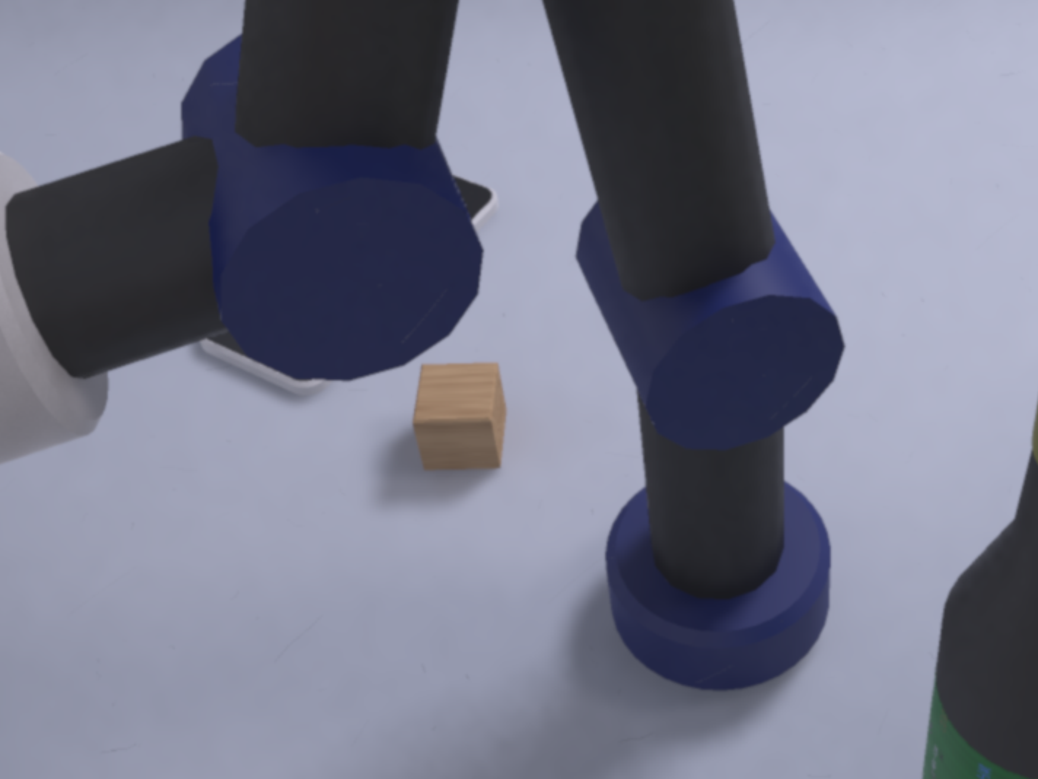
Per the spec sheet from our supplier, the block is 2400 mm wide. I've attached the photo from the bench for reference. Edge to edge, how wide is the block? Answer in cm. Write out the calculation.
2400 mm can't be right, so I'll go by the picture.
Distance from the camera ≈ 63.4 cm
Endpoints: (414, 415), (505, 415)
Apparent size = 505 - 414 = 91 px
Focal length ≈ 1610 px
Actual size = distance from the camera · apparent size / focal length = 63.4 · 91 / 1610 = 3.6 cm
